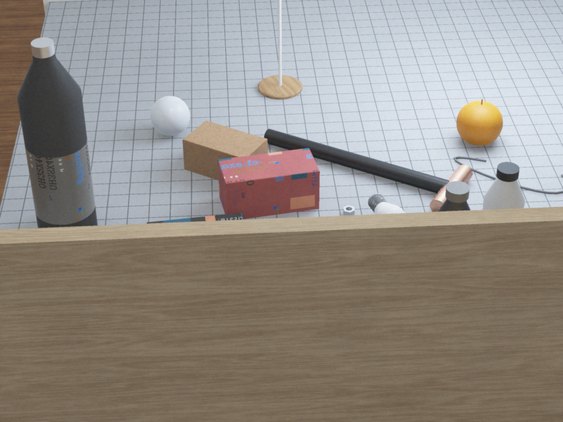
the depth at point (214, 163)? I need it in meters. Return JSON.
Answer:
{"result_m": 1.81}
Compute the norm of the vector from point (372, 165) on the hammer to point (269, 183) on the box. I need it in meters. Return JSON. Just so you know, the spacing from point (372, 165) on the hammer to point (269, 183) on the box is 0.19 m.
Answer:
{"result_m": 0.19}
